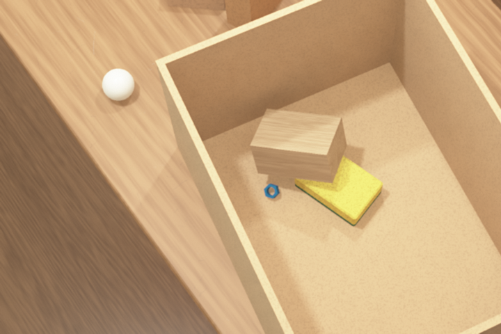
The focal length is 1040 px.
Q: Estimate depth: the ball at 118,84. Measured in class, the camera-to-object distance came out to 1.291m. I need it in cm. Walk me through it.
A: Depth ≈ 129.1 cm (your figure)
Answer: 129.1 cm
